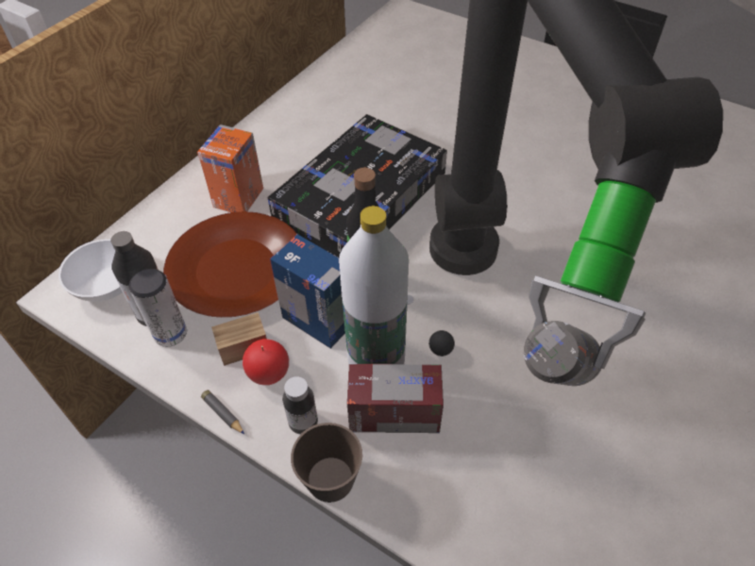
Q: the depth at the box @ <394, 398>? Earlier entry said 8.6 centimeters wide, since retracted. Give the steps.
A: Real size: about 12.7 cm
Edge pixels: (347, 398), (443, 398)
Size in pixels = 443 - 347 = 96 px
Focal length: about 660 px
Distance = focal length * real size / size in pixels = 660 * 12.7 / 96 = 87.3 cm
